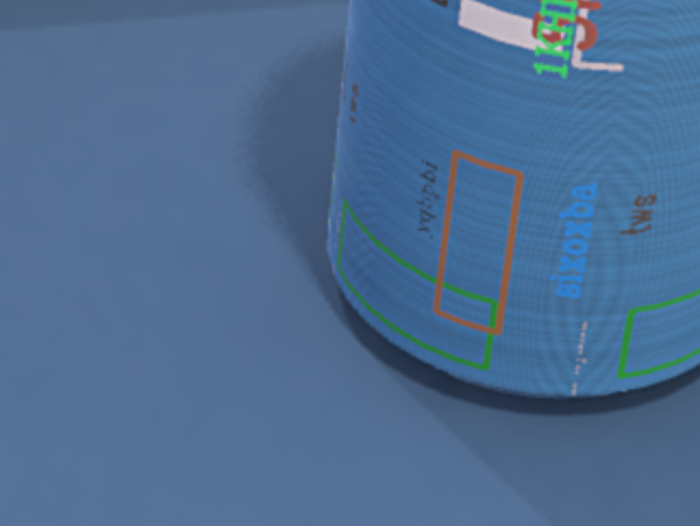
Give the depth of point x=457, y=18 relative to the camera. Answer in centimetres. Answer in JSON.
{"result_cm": 48}
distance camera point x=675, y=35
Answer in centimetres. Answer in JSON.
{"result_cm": 48}
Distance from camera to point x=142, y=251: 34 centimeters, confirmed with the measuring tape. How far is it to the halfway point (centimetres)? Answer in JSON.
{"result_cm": 17}
